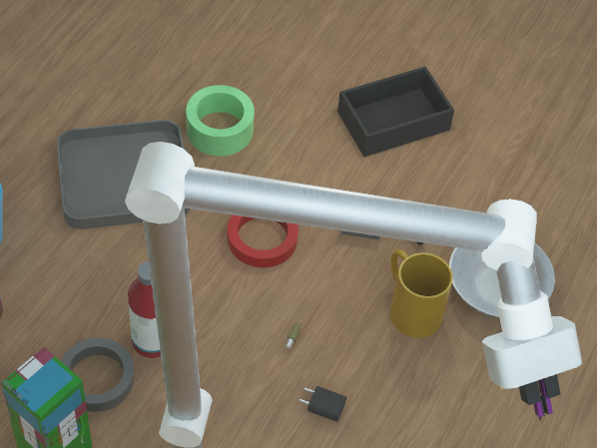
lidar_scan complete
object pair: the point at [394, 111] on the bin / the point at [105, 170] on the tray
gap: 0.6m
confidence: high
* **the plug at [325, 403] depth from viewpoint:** 2.3m.
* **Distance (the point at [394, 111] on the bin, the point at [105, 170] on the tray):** 0.6m.
